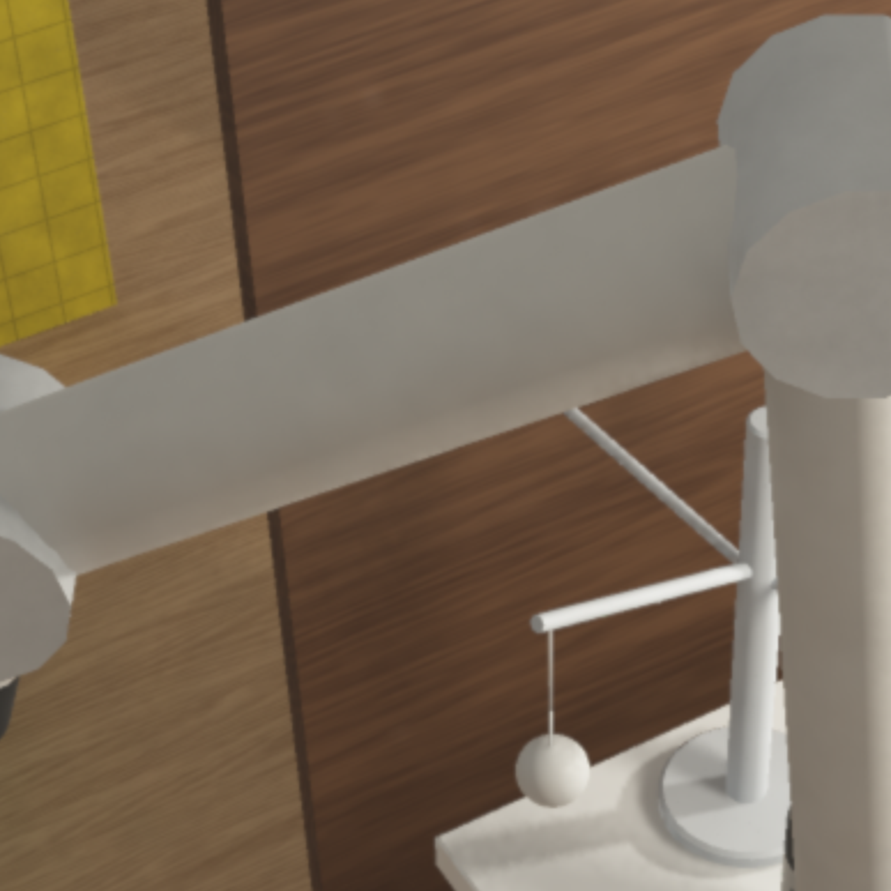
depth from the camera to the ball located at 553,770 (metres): 1.5
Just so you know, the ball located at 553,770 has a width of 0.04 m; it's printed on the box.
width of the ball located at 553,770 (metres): 0.04
